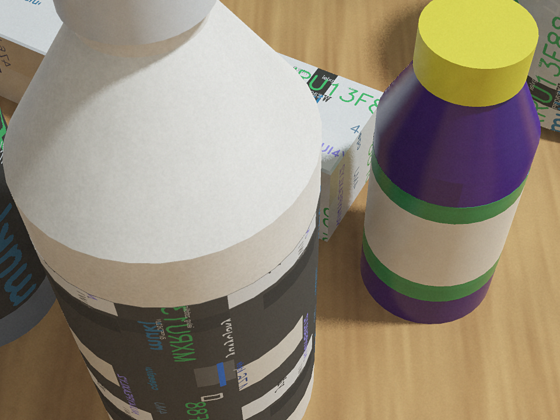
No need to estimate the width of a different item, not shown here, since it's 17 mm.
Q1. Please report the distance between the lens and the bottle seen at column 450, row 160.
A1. It's 221 mm away.

